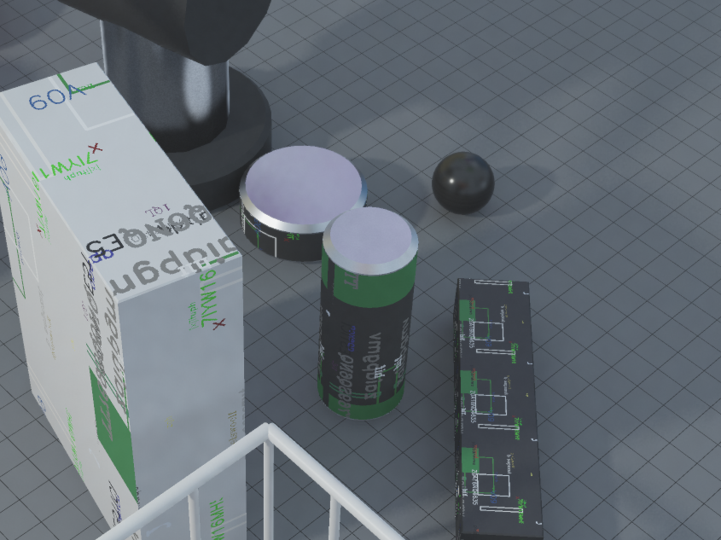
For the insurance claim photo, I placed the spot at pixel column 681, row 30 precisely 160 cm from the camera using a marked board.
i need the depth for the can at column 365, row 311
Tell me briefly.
That's 112.8 cm.
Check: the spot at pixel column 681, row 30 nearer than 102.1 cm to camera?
No.
